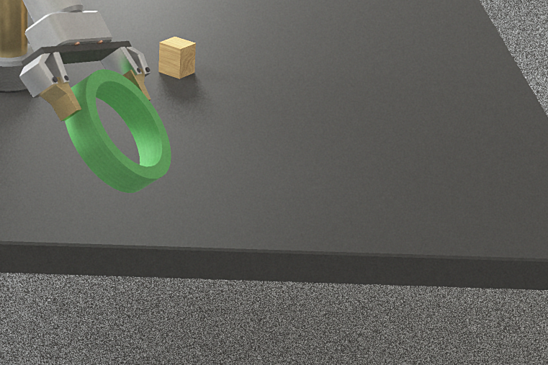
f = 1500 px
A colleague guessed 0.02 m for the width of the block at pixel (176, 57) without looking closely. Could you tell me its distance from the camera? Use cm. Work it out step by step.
True span ≈ 3.8 cm
Edges: (159, 57), (195, 58)
Span in the image = √((195 - 159)² + (58 - 57)²) = 36 px
Distance from the camera = focal length · true span / span in the image = 1500 · 3.8 / 36 = 158.3 cm
